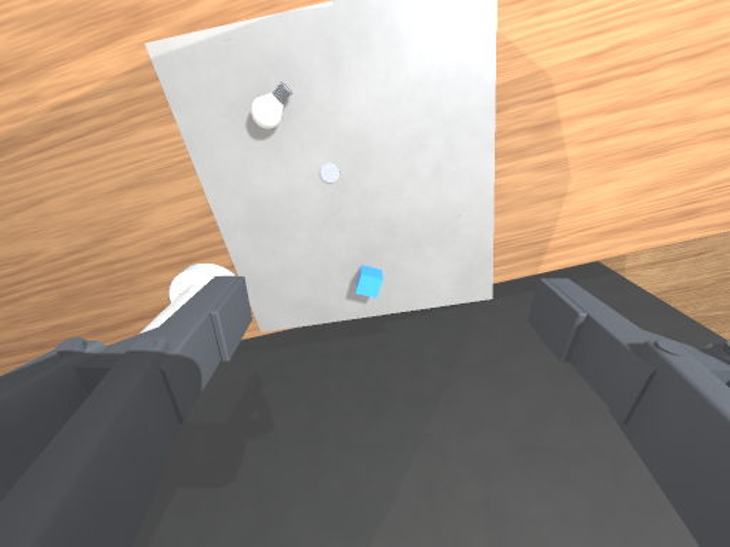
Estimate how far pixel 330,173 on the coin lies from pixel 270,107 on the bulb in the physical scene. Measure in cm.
The direct distance between pixel 270,107 on the bulb and pixel 330,173 on the coin works out to 8.2 cm.

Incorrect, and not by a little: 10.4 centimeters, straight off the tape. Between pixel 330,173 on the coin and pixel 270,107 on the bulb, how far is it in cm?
From pixel 270,107 on the bulb to pixel 330,173 on the coin it is 10.4 cm.

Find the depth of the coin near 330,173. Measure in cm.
The coin near 330,173 has a depth from the camera of 41.9 cm.

